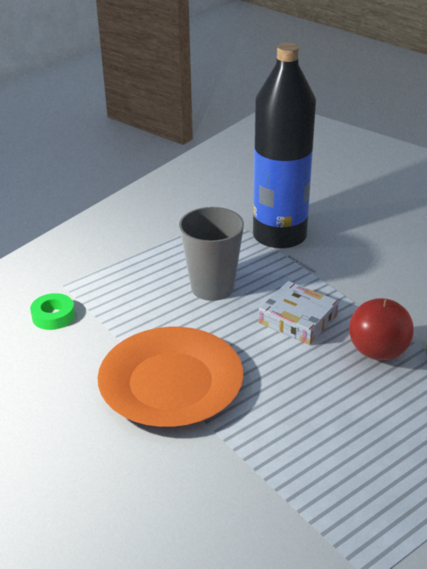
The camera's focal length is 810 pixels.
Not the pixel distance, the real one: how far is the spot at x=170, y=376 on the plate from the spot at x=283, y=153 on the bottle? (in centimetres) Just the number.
37.5
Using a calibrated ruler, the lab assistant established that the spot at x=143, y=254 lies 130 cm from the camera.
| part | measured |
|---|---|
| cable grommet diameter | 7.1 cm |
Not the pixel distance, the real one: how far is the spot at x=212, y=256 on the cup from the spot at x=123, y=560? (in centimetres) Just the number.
44.9
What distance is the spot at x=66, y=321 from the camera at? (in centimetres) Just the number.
115.6
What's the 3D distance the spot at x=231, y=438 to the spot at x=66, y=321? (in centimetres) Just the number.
31.8
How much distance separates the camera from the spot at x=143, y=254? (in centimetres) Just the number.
130
